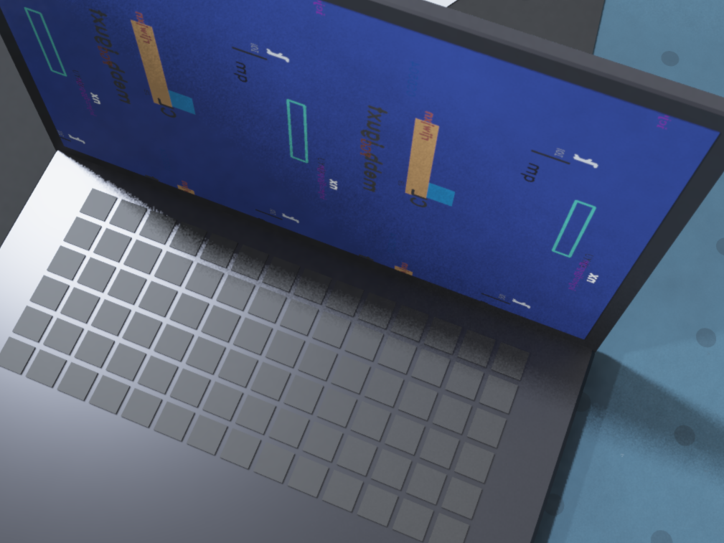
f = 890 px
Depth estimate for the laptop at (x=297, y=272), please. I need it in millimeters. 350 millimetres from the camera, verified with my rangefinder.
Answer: 350 millimetres
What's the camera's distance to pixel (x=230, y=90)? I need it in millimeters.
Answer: 283 millimetres
